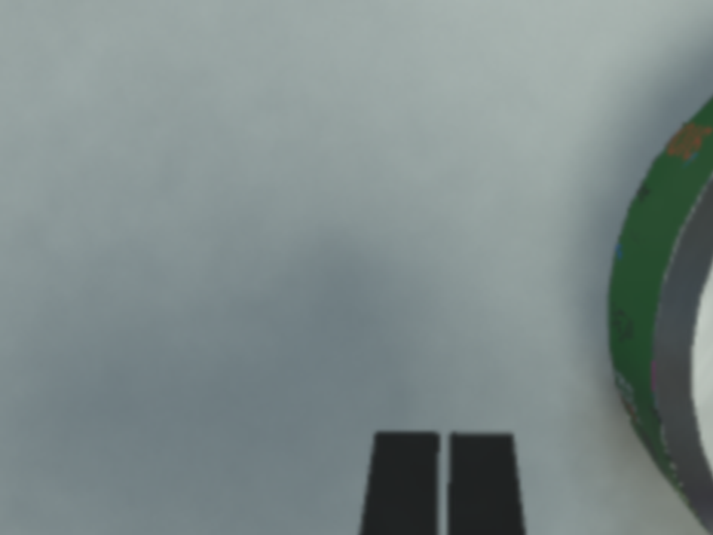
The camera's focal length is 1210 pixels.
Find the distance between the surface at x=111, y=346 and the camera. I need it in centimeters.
19 centimetres
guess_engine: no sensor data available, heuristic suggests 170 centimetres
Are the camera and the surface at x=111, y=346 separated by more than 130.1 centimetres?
no
